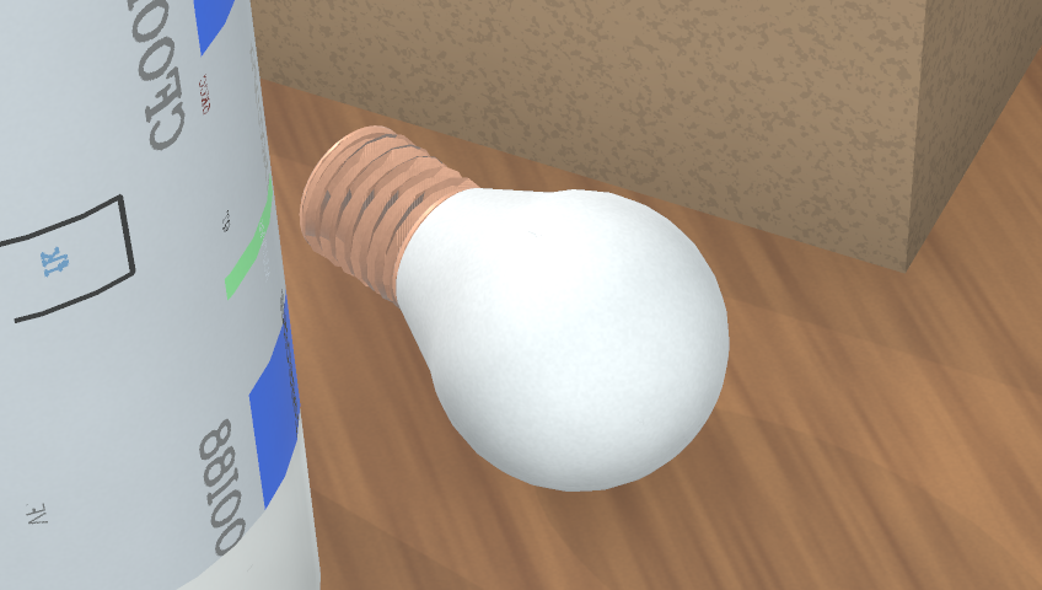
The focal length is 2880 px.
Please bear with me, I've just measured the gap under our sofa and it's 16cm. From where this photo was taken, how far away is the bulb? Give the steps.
True span ≈ 4.2 cm
Opposite edges: (426, 363), (630, 200)
Span in the image = √((630 - 426)² + (363 - 200)²) = 261 px
Depth = focal length · true span / span in the image = 2880 · 4.2 / 261 = 46.3 cm
